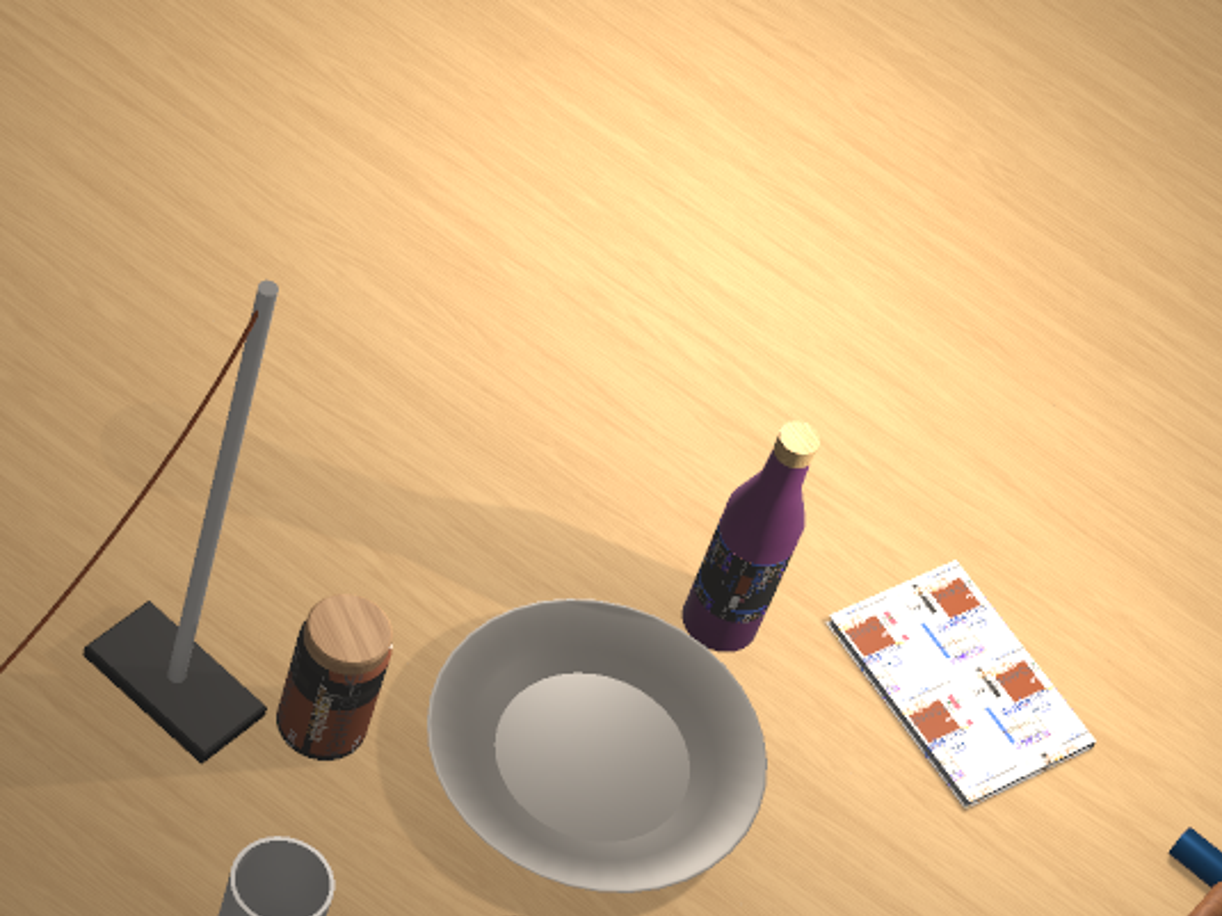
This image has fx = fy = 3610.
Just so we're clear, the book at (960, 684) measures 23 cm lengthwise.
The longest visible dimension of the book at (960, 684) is 23 cm.
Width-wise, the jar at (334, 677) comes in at 8 cm.
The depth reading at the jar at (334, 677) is 310 cm.
